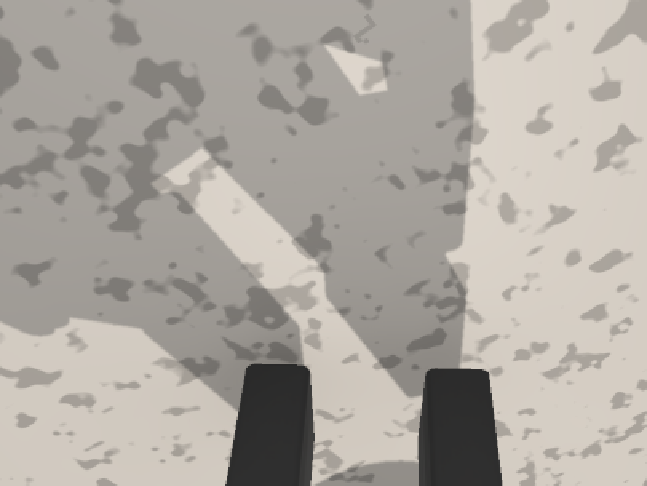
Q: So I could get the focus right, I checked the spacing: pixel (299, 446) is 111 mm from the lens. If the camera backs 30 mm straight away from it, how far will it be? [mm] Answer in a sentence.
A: That would be 141 mm.
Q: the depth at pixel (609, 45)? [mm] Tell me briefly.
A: 94 mm from the camera.
